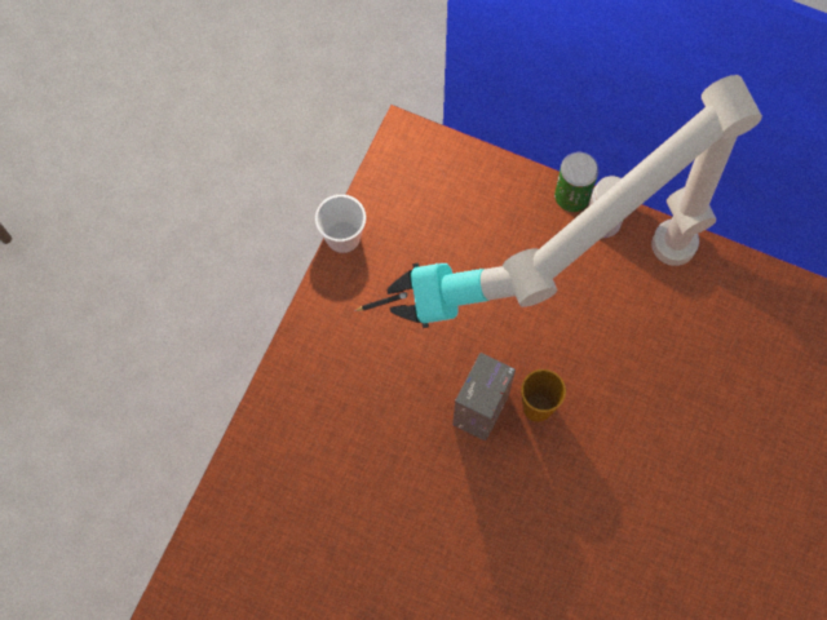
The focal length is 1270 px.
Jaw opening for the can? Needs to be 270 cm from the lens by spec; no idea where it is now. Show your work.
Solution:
Depth ~ 222.4 cm
Opposite edges: (558, 177), (593, 186)
Size in pixels = sqrt((593 - 558)**2 + (186 - 177)**2) = 36 px
Physical size = depth * size in pixels / focal length = 222.4 * 36 / 1270 = 6.3 cm
